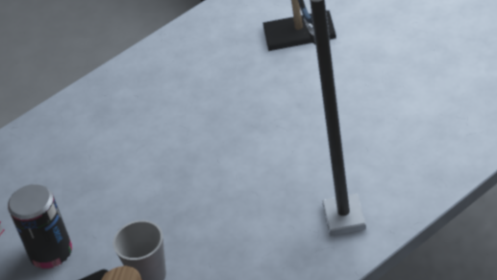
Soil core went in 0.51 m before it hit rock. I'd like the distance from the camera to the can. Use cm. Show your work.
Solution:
True span ≈ 6.5 cm
Endpoints: (19, 234), (62, 217)
Span in the image = √((62 - 19)² + (234 - 217)²) = 46 px
Focal length ≈ 1160 px
Depth = focal length · true span / span in the image = 1160 · 6.5 / 46 = 163.9 cm
